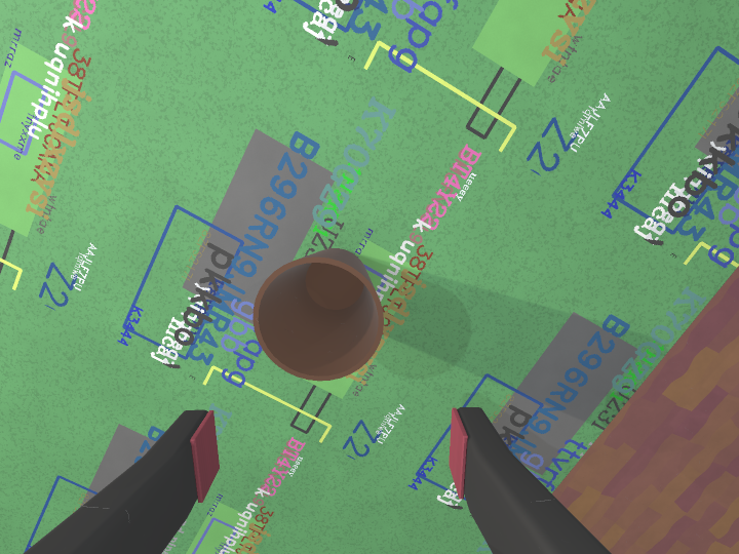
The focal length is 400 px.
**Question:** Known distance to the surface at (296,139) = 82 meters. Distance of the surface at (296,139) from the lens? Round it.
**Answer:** Roughly 0.28 meters. The 82 meters figure must have the wrong number or unit.

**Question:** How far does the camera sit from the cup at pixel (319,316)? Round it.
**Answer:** approx. 0.29 meters

